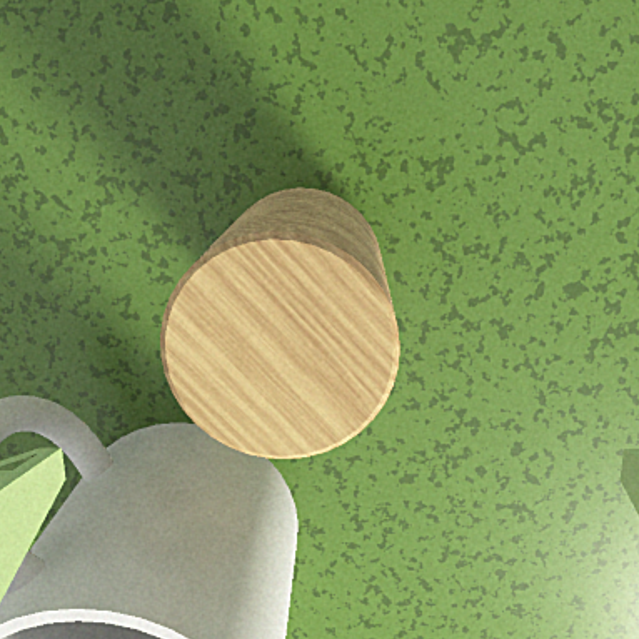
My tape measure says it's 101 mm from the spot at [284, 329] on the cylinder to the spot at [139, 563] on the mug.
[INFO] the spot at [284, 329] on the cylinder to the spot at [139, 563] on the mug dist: 101 mm
